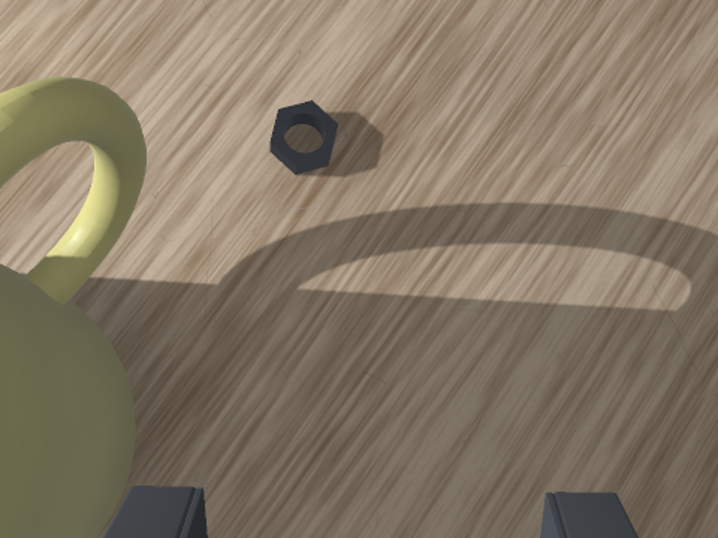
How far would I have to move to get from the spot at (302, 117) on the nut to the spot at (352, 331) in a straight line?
approximately 58 mm

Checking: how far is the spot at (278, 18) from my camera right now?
approximately 223 mm

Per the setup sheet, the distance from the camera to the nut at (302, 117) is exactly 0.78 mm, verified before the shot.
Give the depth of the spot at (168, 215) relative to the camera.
approximately 212 mm

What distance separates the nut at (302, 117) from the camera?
About 214 mm, going by the photo. Is 0.78 mm a typo?

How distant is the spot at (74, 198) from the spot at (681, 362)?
approximately 169 mm

